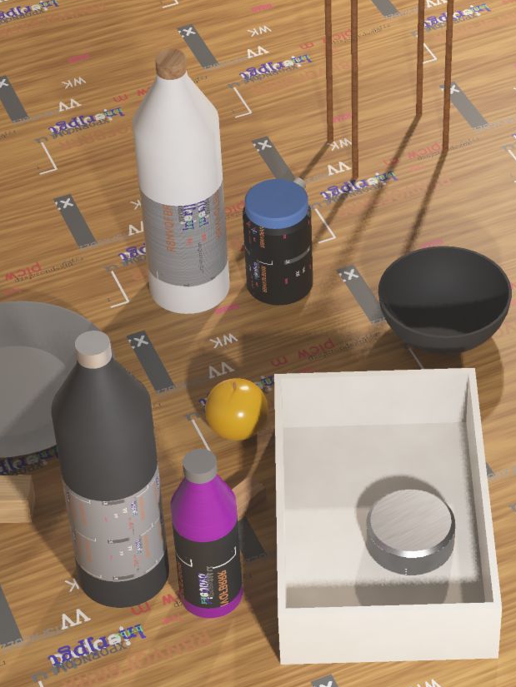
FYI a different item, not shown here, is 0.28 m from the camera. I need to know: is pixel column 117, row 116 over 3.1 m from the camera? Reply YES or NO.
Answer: NO
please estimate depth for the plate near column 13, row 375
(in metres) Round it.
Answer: 2.1
